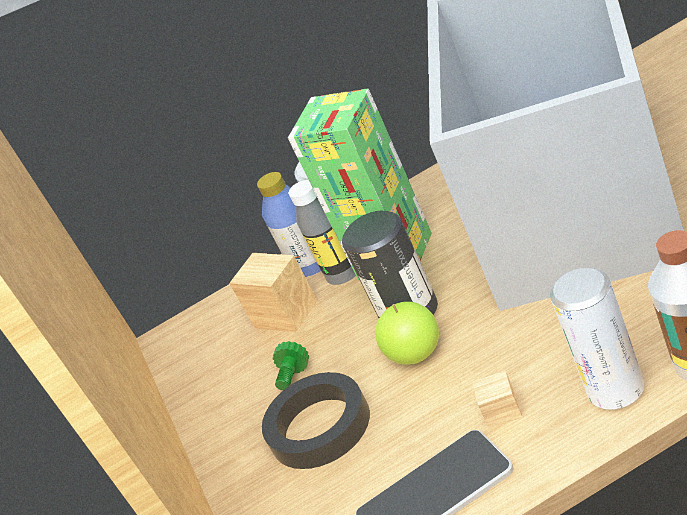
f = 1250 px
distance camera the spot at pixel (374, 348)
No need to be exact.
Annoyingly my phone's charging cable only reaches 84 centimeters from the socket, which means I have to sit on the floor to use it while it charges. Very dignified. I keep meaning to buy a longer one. 133 centimeters
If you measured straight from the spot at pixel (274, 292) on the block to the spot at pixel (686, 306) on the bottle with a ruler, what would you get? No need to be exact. 48 centimeters
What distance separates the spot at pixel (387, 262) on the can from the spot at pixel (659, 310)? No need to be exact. 30 centimeters
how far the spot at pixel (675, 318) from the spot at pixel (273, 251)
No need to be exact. 166 centimeters
